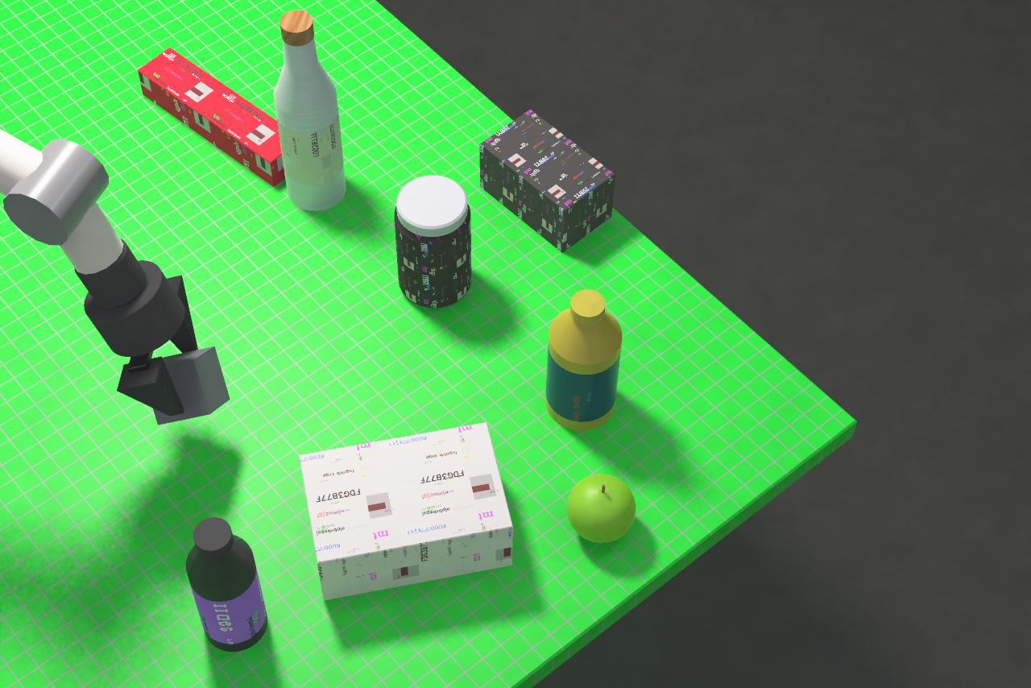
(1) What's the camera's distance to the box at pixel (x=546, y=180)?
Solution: 1.66 metres
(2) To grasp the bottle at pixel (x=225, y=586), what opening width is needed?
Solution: 0.05 metres
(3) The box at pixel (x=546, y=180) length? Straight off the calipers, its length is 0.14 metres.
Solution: 0.14 metres
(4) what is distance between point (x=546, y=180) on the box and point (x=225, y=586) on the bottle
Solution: 0.54 metres
